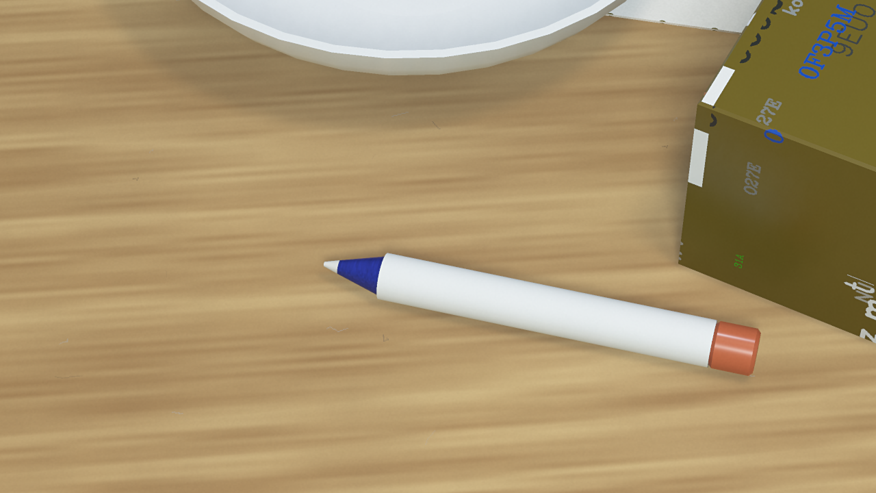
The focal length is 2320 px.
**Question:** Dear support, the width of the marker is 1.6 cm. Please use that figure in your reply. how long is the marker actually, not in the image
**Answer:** 14.9 cm

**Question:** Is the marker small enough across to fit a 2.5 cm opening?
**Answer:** yes

